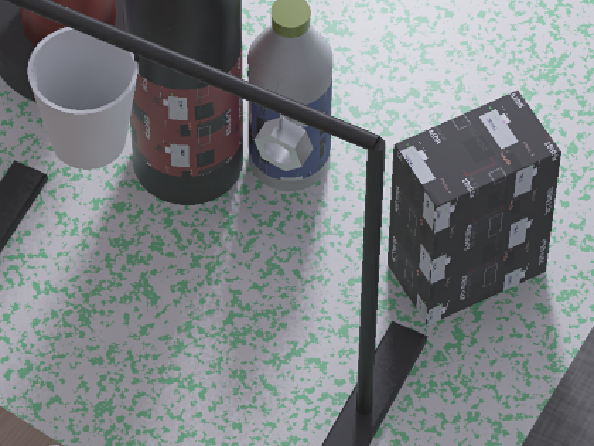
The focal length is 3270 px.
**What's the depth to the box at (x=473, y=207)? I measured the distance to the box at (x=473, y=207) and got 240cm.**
240cm

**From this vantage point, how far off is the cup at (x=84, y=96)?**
229cm

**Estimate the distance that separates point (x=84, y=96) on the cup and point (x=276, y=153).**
16cm

